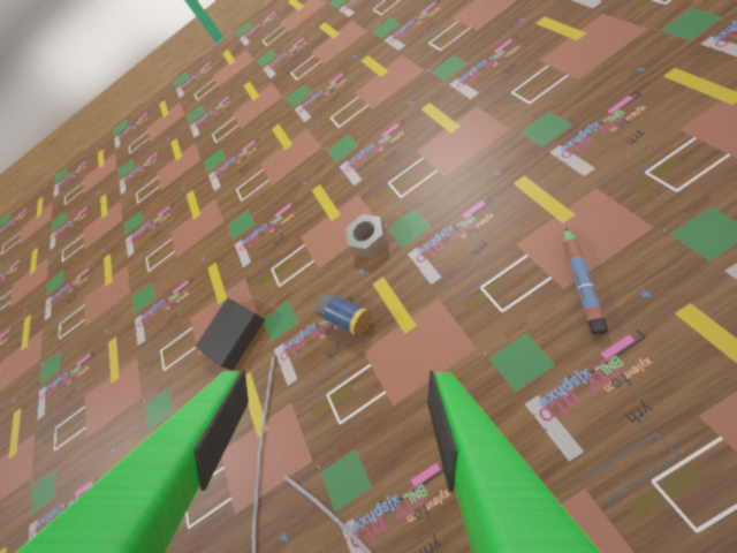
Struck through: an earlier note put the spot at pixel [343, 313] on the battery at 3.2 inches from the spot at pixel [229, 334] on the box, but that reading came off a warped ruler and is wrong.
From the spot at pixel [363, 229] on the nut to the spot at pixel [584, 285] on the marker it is 8.4 inches.
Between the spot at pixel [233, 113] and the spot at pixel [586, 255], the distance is 23.2 inches.
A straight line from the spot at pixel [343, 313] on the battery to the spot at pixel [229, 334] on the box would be 5.4 inches long.
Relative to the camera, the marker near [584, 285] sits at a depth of 10.9 inches.
